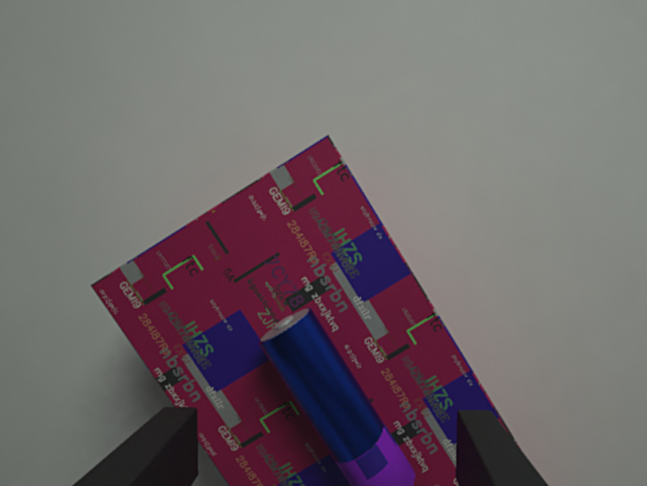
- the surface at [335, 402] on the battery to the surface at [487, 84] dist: 7 inches
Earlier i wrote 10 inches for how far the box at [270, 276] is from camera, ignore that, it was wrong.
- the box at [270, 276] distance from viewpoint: 6 inches
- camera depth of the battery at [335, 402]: 5 inches
